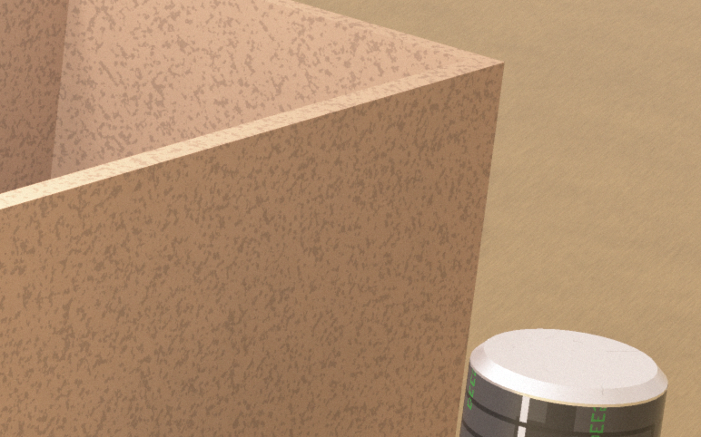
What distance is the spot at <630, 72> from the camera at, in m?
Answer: About 2.43 m from the camera.
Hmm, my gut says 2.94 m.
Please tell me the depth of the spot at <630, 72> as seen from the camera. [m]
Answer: The camera is 2.43 m from the spot at <630, 72>.
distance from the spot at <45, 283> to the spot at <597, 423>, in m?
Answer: Around 0.18 m.
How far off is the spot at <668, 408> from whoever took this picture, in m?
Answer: It's roughly 1.95 m from the lens.
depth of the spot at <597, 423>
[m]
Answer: Depth: 1.58 m.
